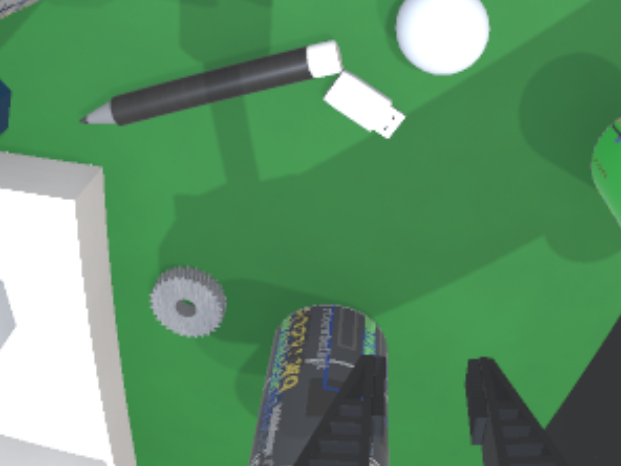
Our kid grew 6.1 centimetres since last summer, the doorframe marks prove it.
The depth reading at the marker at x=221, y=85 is 29 centimetres.
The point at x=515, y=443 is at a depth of 11 centimetres.
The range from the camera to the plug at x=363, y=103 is 30 centimetres.
